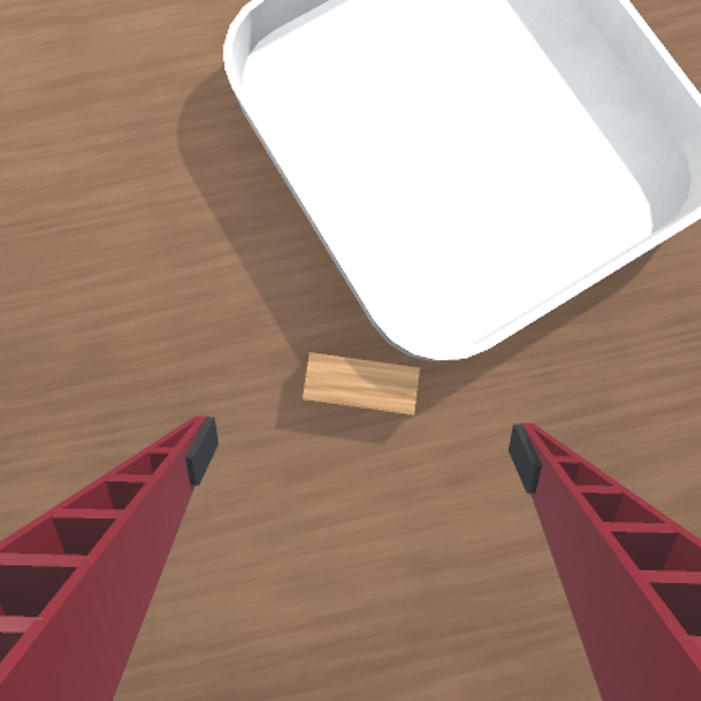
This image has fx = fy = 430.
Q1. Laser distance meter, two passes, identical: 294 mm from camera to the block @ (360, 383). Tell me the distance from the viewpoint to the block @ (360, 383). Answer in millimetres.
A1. 294 mm

